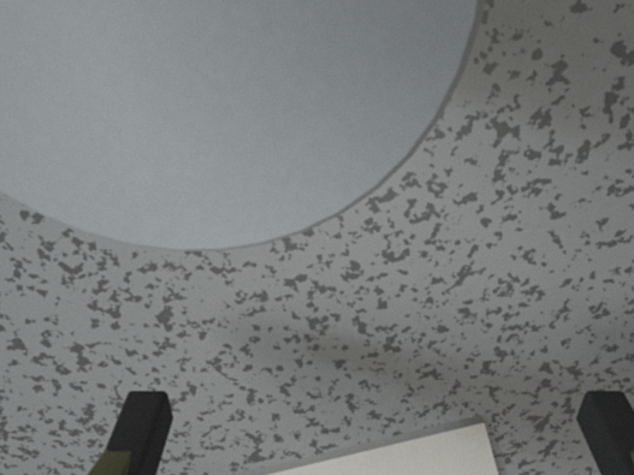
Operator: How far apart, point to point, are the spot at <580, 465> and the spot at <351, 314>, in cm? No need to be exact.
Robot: 13 cm.
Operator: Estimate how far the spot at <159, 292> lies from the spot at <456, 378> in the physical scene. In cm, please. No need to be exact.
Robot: 10 cm.
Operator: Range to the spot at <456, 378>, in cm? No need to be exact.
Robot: 19 cm.
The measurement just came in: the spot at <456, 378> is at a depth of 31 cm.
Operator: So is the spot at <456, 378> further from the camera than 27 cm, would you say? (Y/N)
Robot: Y.
